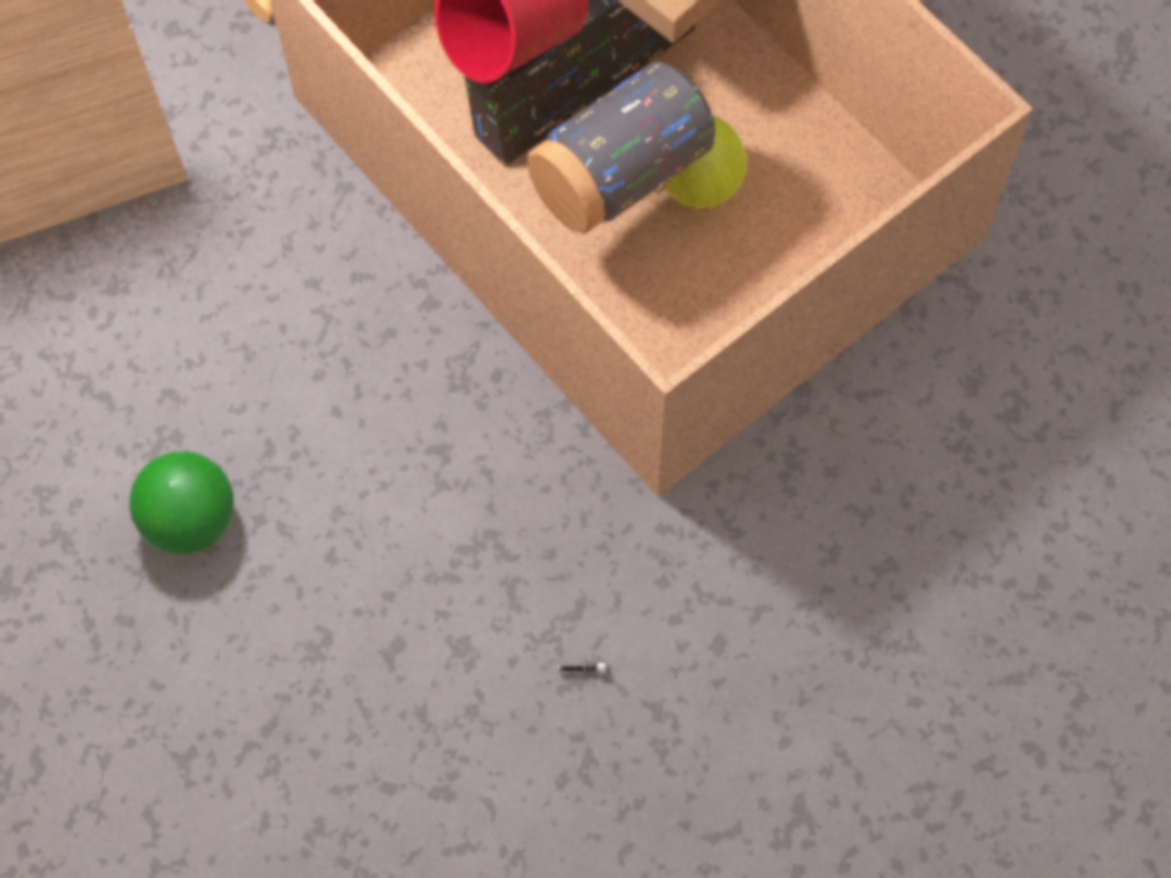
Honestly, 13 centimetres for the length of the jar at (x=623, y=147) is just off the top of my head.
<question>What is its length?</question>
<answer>12 centimetres</answer>
